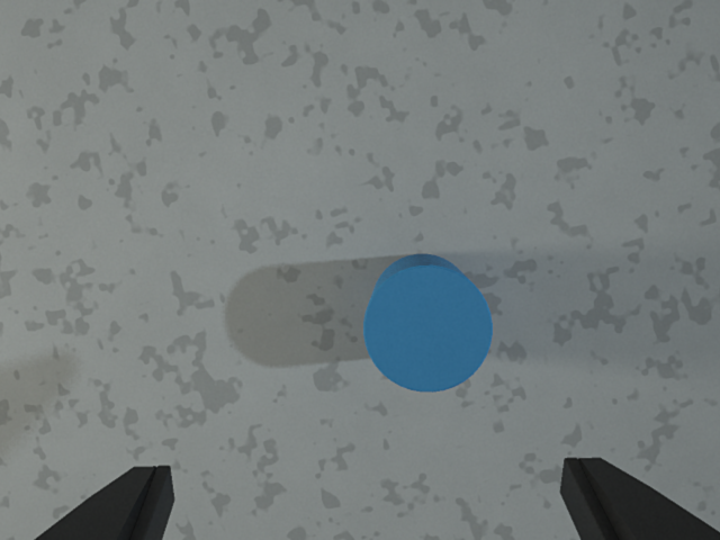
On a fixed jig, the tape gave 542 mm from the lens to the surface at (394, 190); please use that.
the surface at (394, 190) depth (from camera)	542 mm
